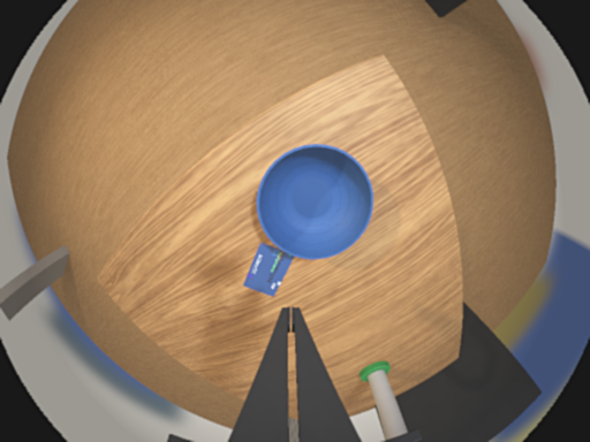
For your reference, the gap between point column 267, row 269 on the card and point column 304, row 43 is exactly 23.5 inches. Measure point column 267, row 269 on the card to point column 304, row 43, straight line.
23.5 inches

